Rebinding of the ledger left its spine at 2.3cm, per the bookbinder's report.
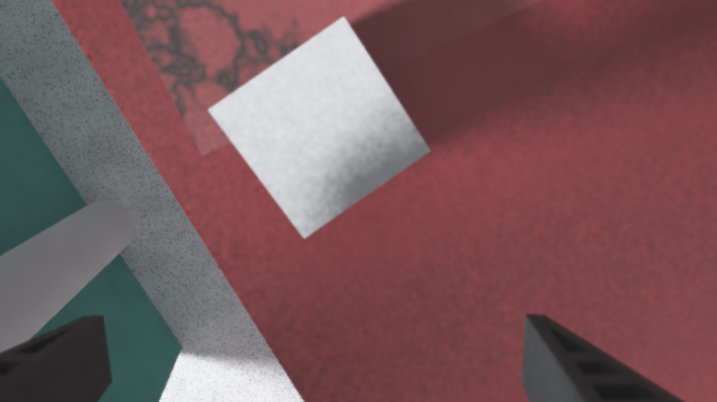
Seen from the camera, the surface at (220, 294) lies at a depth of 98cm.
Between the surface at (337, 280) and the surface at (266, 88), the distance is 9cm.
